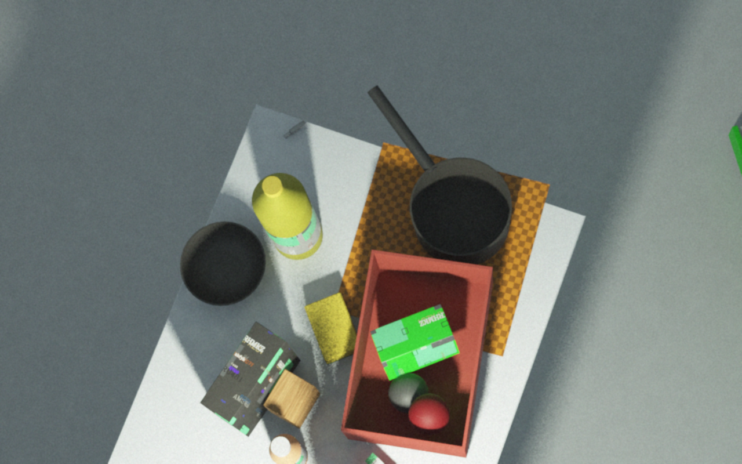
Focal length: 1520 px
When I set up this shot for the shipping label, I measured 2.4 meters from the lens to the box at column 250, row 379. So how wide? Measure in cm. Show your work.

Distance from the camera = 240.0 cm, as given
Edges: (224, 420), (280, 337)
Apparent span = sqrt((280 - 224)**2 + (420 - 337)**2) = 100 px
Real span = distance from the camera * apparent span / focal length = 240.0 * 100 / 1520 = 15.8 cm
